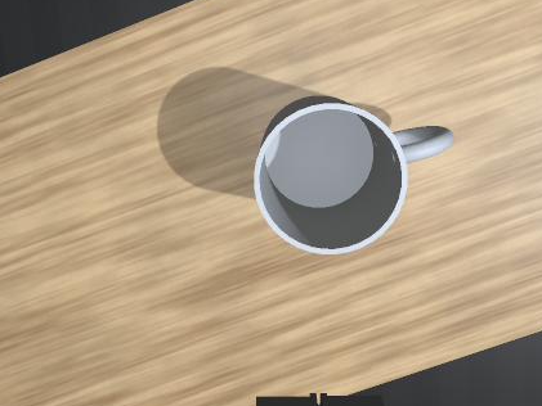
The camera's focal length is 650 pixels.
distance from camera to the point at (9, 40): 435 millimetres
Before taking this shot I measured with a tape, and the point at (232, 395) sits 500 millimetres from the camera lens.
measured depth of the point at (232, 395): 500 millimetres
